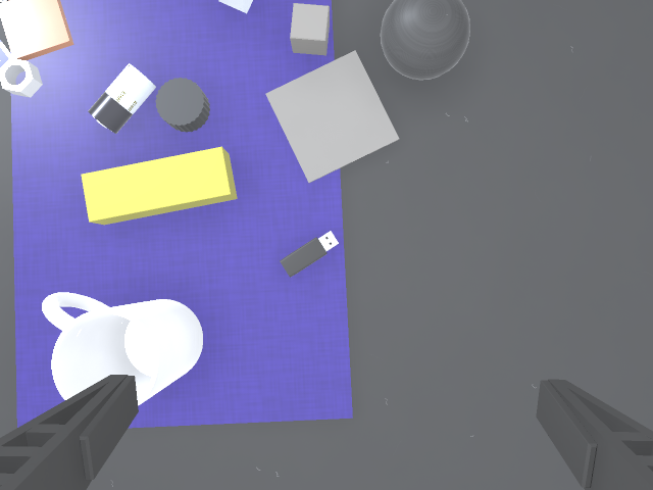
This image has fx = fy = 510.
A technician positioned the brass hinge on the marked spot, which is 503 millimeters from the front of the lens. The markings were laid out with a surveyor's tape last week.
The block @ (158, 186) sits 386 millimeters from the camera.
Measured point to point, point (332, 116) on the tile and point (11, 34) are 271 millimeters apart.
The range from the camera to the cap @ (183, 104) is 396 millimeters.
